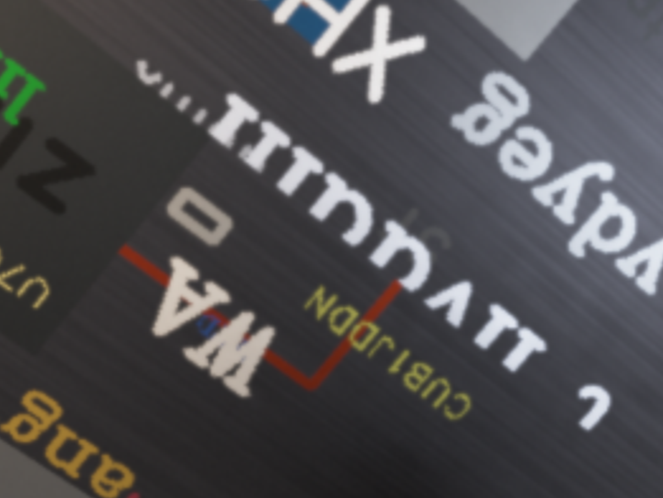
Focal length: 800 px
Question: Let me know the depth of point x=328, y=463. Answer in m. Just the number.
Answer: 0.159

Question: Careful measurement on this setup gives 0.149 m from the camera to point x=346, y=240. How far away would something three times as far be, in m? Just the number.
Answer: 0.447

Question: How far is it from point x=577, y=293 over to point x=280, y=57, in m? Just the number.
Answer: 0.069

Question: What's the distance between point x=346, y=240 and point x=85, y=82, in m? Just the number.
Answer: 0.051

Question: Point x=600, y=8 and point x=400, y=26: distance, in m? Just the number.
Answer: 0.036

